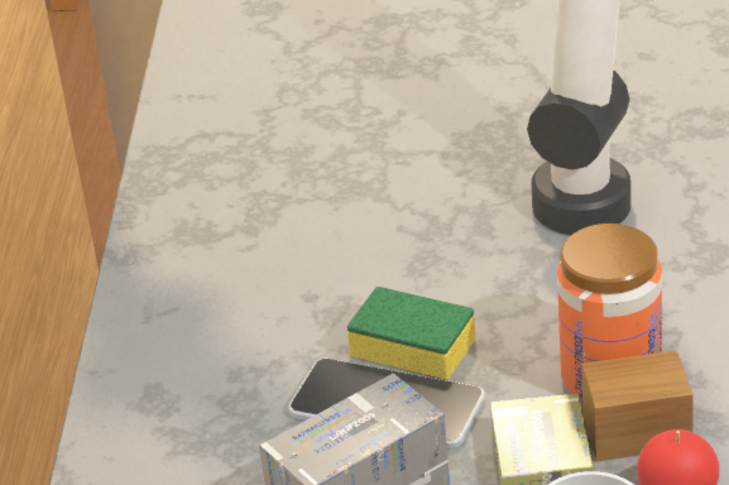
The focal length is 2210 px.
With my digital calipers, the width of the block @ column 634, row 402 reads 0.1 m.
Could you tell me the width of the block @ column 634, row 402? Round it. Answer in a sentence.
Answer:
The width across the block @ column 634, row 402 works out to 0.1 m.
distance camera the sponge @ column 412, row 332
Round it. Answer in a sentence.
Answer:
The sponge @ column 412, row 332 sits 2 m from the camera.
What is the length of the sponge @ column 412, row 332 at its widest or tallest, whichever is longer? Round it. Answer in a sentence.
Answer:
The span of the sponge @ column 412, row 332 along its longest direction is 0.1 m.
